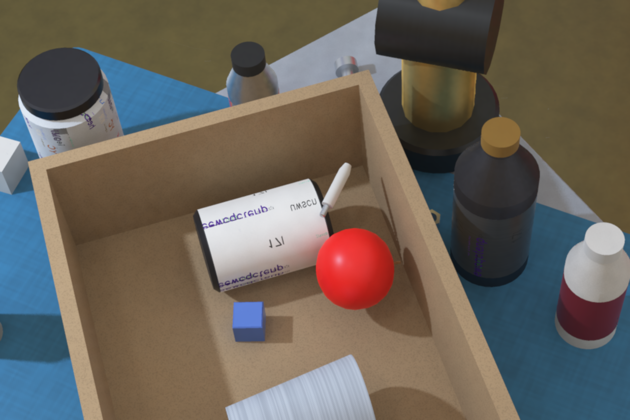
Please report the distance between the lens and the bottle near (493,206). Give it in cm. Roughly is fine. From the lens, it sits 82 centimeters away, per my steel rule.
82

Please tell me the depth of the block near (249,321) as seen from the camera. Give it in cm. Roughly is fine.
87

